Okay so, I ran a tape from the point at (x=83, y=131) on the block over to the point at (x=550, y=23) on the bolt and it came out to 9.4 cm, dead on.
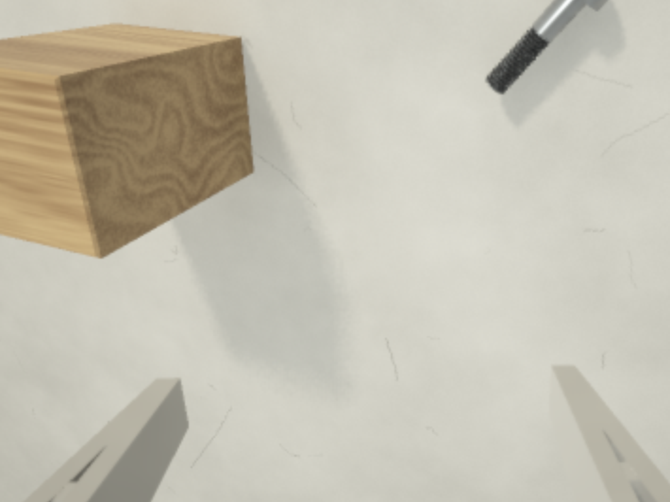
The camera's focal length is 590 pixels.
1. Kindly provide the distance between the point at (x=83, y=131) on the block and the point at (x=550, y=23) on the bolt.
9.4 cm
